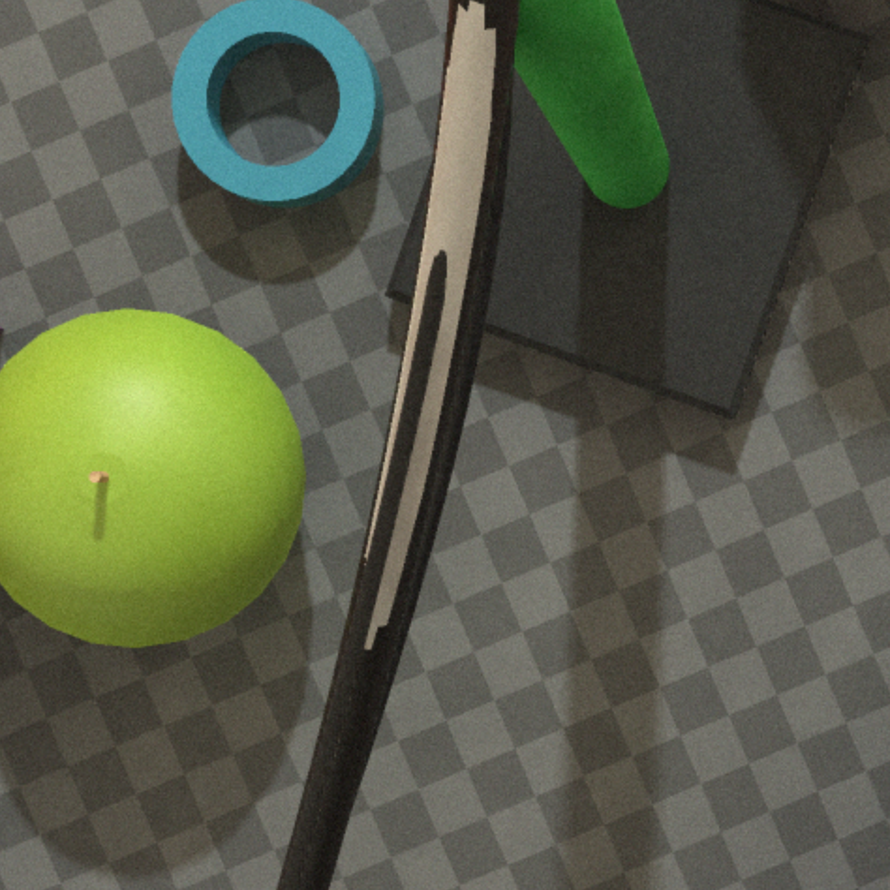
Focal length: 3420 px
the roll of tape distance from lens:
0.816 m
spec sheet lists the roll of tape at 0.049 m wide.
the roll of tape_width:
0.049 m
